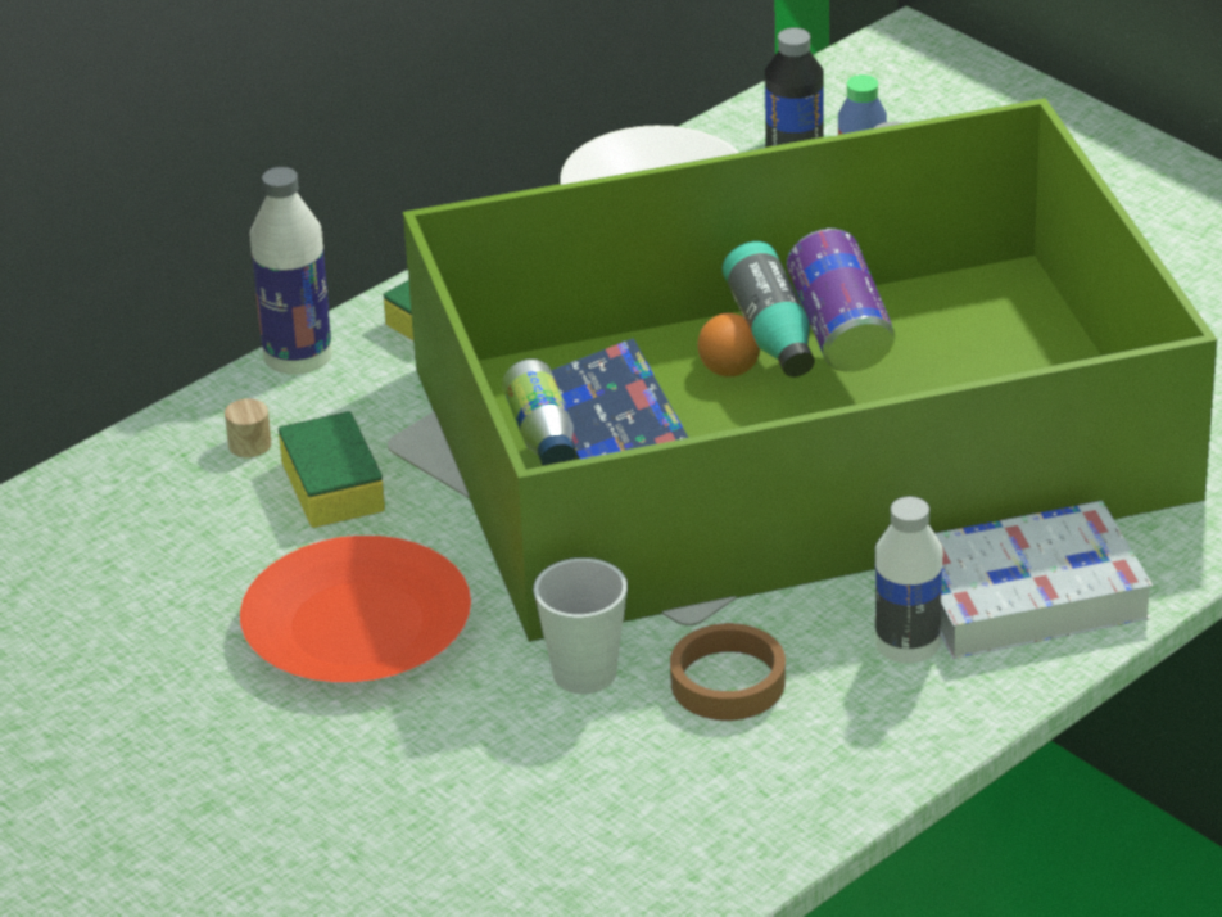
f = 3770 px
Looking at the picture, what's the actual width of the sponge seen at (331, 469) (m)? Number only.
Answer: 0.07
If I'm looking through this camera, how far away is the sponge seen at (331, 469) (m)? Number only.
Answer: 3.21
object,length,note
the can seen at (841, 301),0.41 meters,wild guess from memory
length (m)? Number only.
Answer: 0.13
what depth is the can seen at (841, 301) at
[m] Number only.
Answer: 3.28
